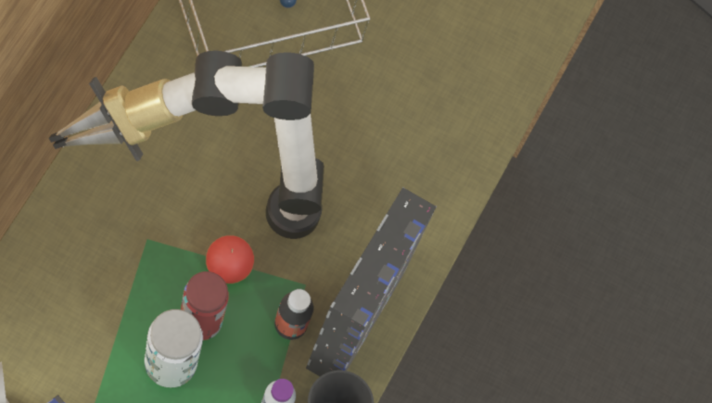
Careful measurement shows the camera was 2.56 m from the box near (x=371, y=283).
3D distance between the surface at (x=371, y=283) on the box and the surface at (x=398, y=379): 1.27 m.
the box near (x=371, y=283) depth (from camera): 2.56 m.
